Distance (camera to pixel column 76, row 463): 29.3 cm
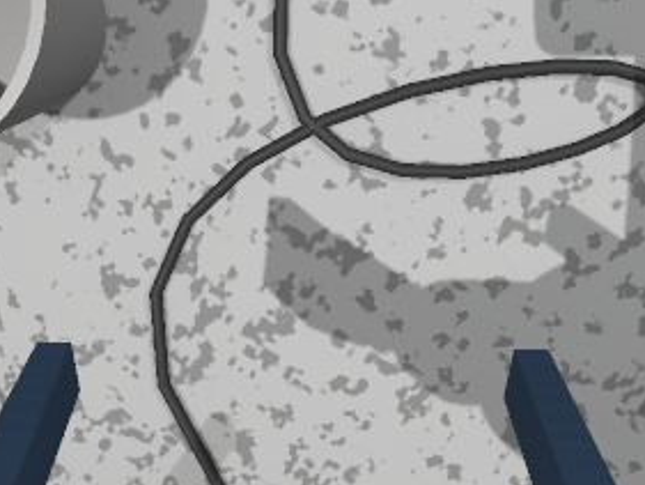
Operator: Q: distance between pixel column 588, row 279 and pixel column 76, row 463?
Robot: 20.5 cm
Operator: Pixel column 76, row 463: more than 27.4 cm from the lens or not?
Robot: yes
